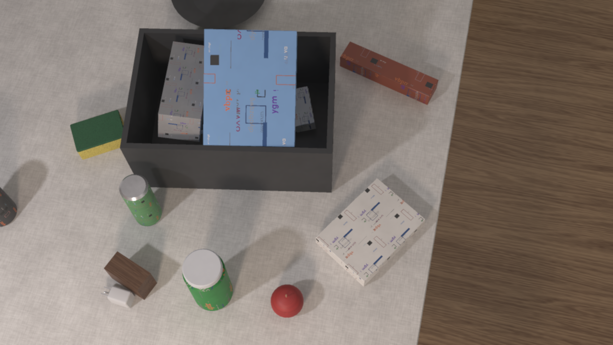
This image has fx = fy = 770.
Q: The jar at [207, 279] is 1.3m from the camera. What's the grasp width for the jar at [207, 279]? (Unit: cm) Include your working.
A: Depth ≈ 130.0 cm, as given
Endpoints: (189, 289), (226, 270)
Span in pixels = √((226 − 189)² + (289 − 270)²) = 42 px
Physical span = depth × span in pixels ÷ focal length = 130.0 × 42 ÷ 770 = 7.1 cm
